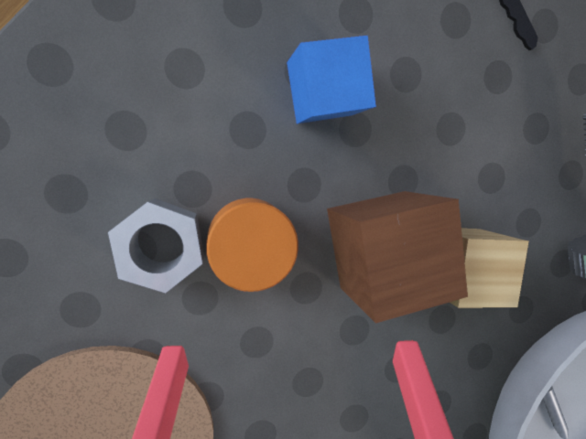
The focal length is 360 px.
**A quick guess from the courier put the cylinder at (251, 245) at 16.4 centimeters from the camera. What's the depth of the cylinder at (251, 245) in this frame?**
14.5 centimeters

